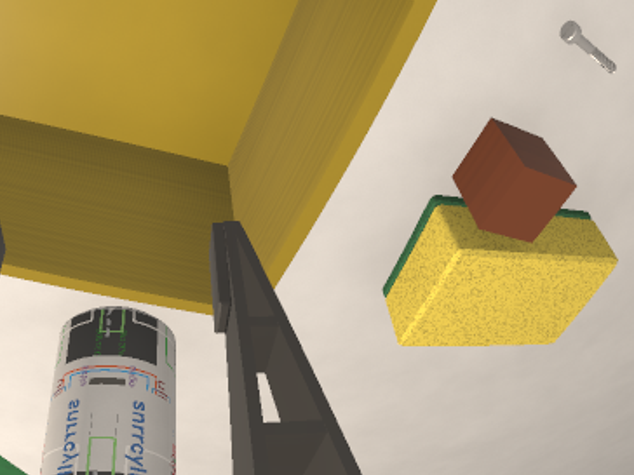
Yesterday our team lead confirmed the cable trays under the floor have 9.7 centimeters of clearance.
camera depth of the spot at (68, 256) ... 17.4 centimeters
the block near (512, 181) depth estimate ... 24 centimeters
